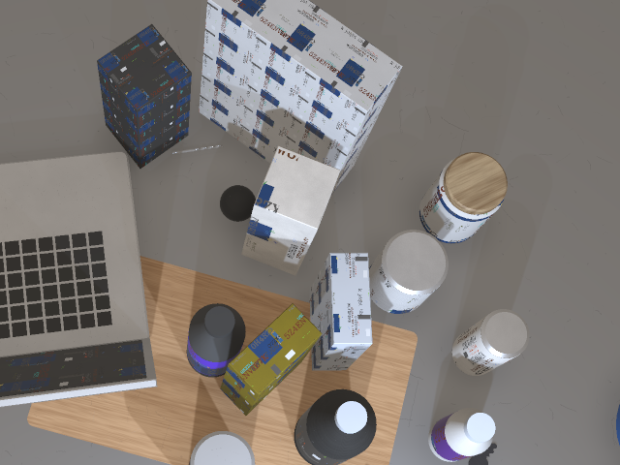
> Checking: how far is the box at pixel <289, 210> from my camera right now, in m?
Estimated at 1.15 metres.
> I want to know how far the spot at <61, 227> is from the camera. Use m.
Around 1.31 metres.
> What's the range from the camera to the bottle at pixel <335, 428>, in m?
It's about 1.126 metres away.
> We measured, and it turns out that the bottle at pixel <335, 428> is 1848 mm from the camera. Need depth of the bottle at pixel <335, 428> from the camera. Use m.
The depth is 1.848 metres.
